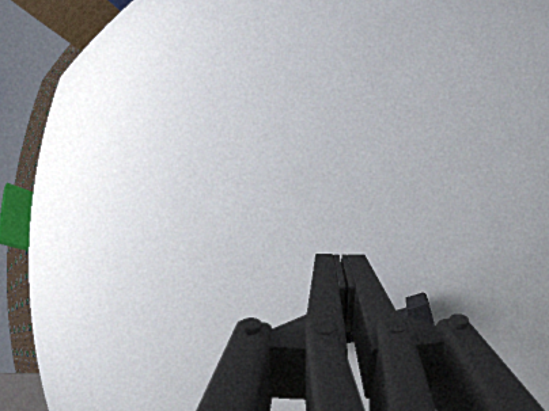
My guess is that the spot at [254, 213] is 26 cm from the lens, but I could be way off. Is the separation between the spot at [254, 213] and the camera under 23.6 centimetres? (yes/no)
Yes
